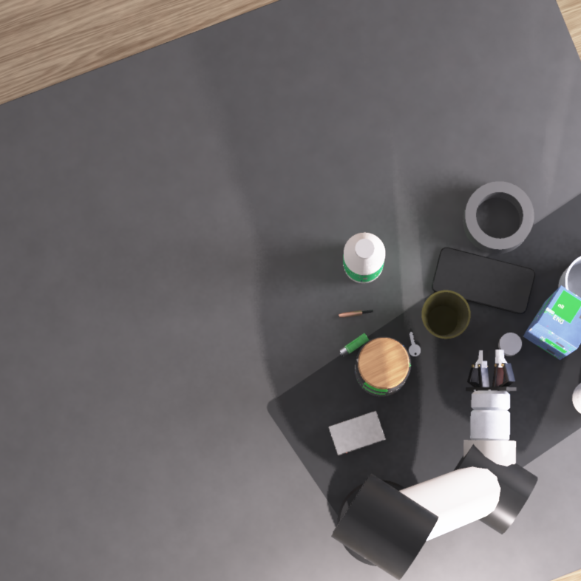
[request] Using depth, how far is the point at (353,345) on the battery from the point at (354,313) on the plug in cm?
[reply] Around 5 centimeters
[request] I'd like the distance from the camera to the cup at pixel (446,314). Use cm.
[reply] Around 266 centimeters
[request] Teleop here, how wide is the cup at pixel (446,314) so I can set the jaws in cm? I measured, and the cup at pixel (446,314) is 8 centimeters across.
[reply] 8 centimeters
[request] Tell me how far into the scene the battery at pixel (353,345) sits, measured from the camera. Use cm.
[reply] Around 259 centimeters
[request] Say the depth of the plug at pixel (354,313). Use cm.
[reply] Around 260 centimeters
